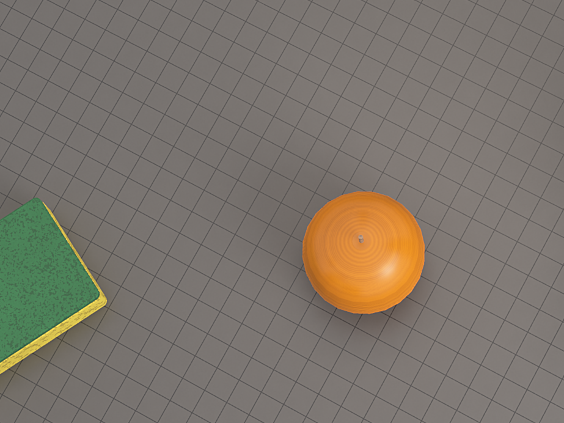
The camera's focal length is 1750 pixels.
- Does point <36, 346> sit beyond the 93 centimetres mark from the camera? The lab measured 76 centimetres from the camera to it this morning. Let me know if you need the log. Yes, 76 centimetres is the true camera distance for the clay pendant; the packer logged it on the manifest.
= no
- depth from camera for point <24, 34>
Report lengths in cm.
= 80
